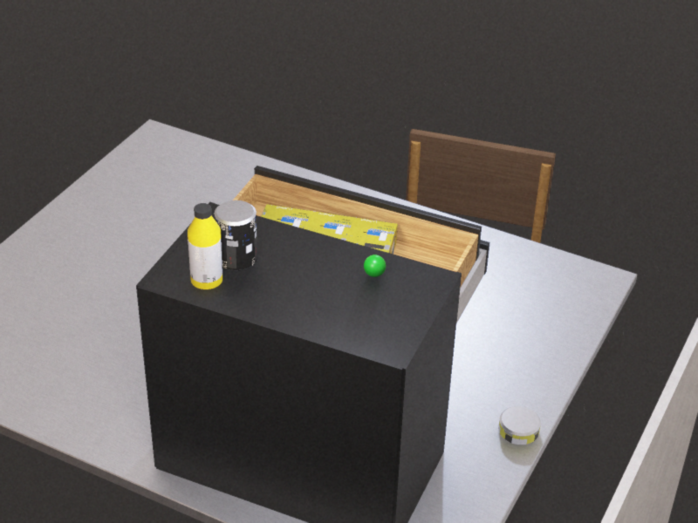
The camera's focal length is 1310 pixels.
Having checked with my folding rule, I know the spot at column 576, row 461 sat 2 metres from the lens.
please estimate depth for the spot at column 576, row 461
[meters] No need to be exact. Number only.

2

